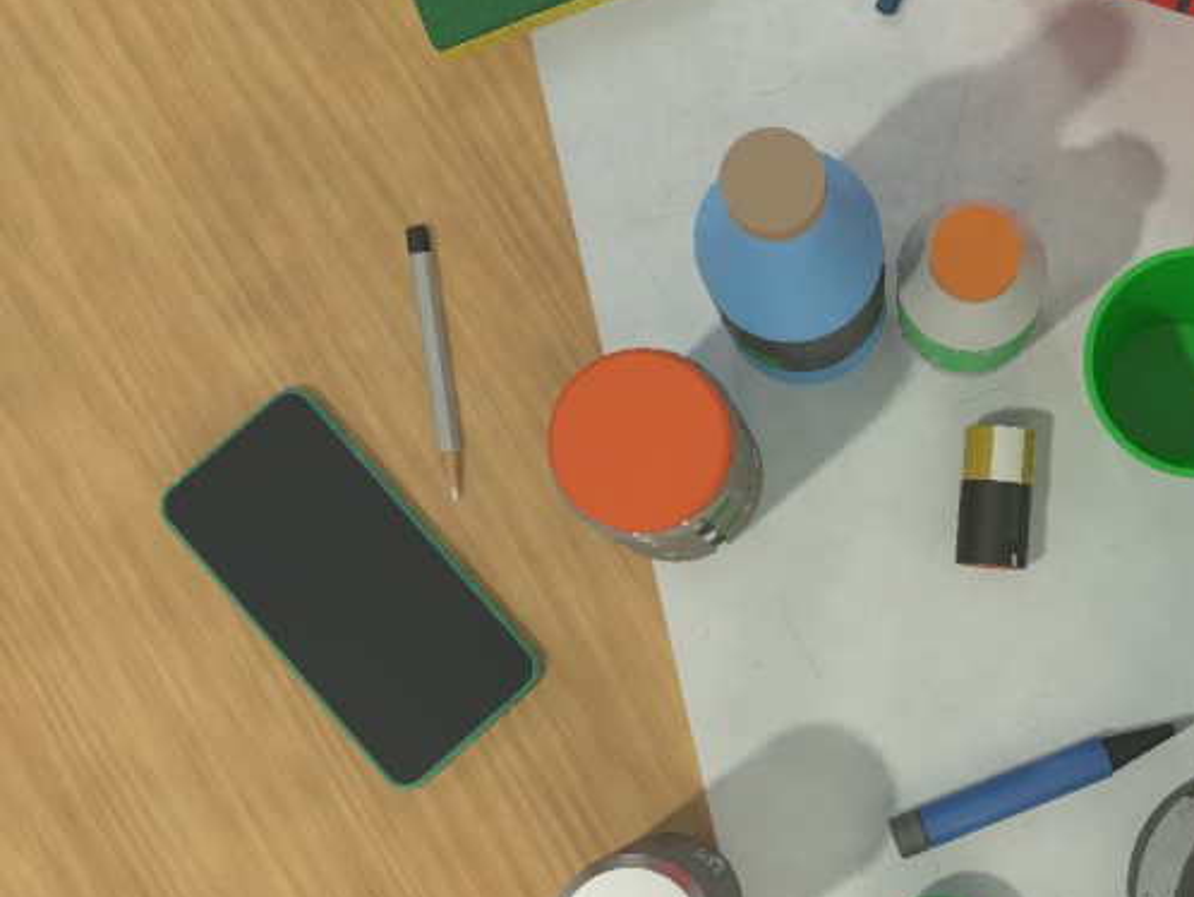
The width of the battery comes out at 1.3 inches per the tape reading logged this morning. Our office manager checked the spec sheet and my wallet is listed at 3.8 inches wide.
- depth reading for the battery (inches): 47.1
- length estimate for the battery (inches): 2.6
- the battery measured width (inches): 1.3
